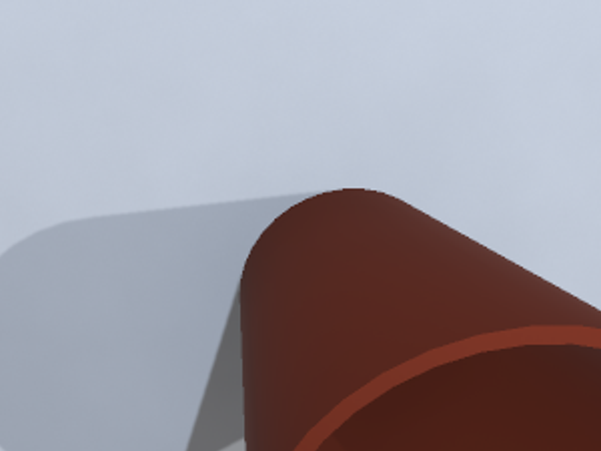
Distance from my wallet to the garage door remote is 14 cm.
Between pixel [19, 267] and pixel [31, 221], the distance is 1.4 cm.
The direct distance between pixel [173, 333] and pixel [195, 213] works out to 3.7 cm.
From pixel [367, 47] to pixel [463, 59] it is 2.5 cm.
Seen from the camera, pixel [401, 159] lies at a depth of 22.4 cm.
